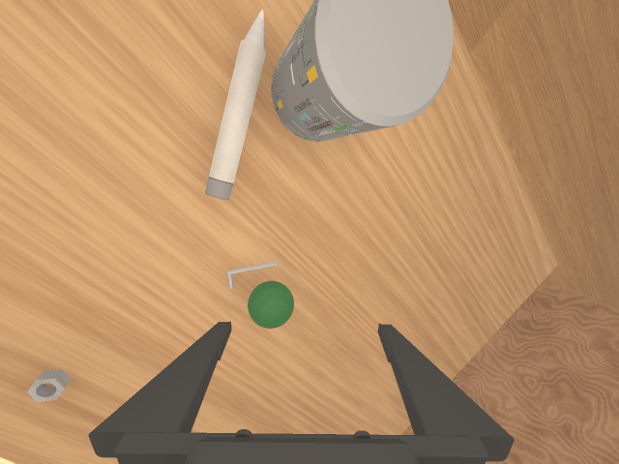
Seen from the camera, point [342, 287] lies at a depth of 277 millimeters.
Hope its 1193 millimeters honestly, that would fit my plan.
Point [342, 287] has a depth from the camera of 277 millimeters.
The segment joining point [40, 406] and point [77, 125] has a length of 220 millimeters.
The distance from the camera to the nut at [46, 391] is 207 millimeters.
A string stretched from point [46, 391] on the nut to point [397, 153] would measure 354 millimeters.
